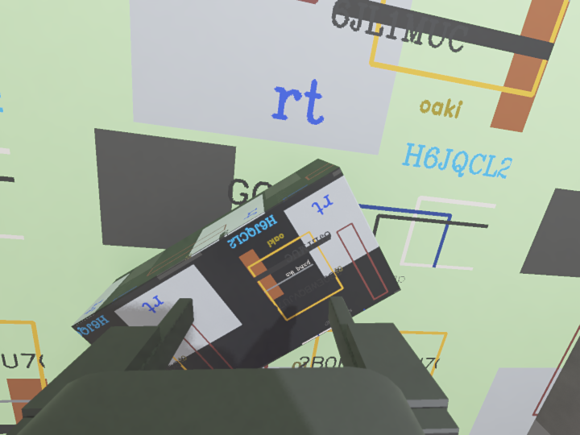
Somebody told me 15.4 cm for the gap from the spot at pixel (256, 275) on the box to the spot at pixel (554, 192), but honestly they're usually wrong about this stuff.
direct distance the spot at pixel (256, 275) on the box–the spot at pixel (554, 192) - 27.6 cm
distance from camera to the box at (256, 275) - 16.4 cm
